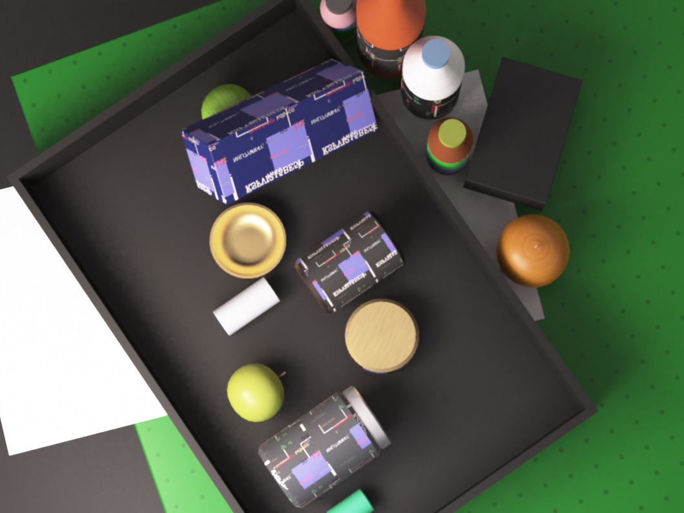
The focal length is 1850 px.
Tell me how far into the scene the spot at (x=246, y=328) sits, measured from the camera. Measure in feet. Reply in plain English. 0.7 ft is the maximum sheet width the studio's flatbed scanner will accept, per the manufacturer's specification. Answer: About 7.1 ft.
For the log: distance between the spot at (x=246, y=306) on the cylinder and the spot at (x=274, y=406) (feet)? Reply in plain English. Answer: Around 0.4 ft.
